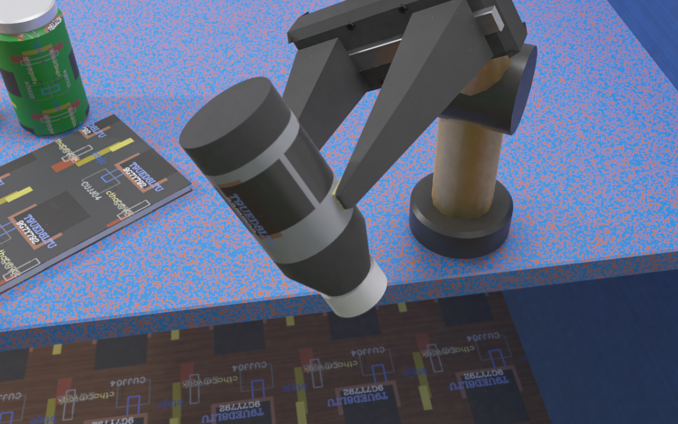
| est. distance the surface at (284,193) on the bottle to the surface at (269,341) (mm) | 1333 |
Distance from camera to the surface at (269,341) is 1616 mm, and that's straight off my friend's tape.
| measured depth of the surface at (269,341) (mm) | 1616 |
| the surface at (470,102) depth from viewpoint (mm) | 608 |
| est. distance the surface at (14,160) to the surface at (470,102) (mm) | 489 |
